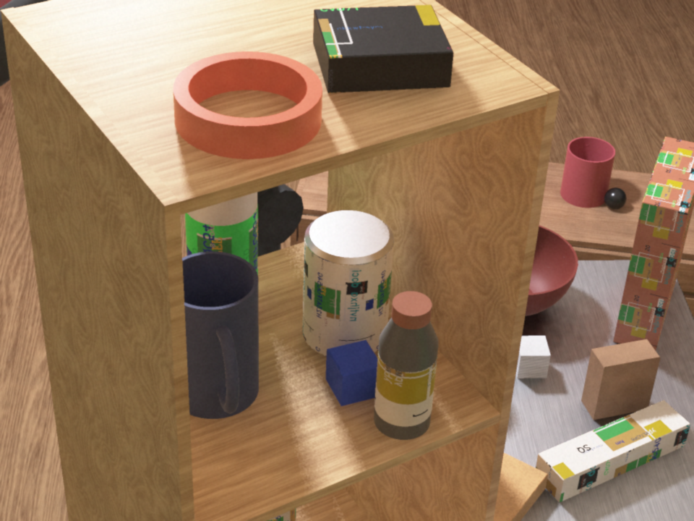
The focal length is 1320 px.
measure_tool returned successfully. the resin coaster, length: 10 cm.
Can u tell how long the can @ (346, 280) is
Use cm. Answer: 11.2
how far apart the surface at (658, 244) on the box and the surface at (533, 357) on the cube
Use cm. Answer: 19.7
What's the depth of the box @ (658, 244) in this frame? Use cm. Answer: 153.8
